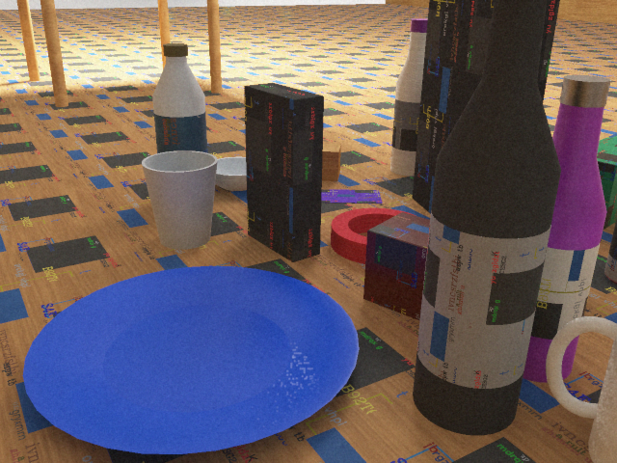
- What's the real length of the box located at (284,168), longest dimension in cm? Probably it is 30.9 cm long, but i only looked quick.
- 18.5 cm
